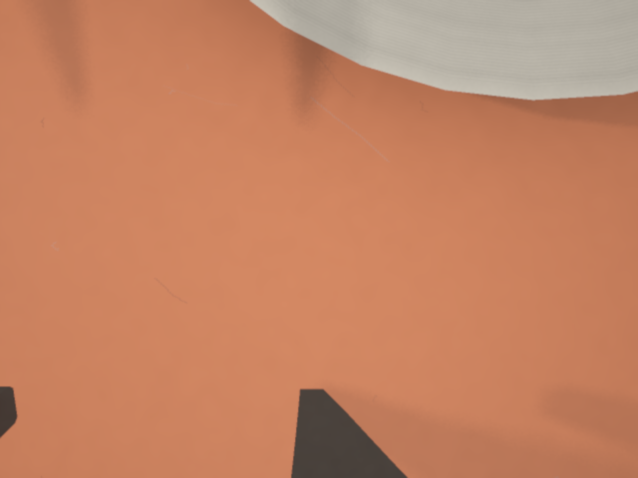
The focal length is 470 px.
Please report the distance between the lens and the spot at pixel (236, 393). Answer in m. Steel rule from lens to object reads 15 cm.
0.15 meters
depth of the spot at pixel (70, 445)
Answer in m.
0.153 meters
